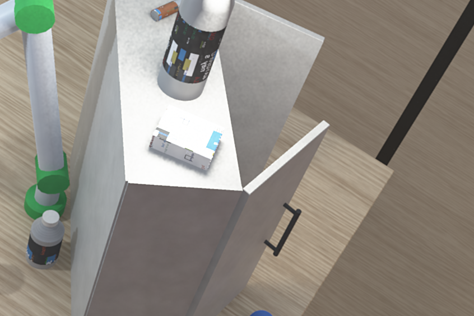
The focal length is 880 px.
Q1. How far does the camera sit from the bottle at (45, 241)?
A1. 162 centimeters

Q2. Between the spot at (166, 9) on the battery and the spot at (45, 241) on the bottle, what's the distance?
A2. 49 centimeters

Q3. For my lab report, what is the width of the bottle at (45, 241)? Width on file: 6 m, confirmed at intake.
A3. That 6 m doesn't fit this picture. I'd estimate 6 centimeters.

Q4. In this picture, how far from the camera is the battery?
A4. 150 centimeters

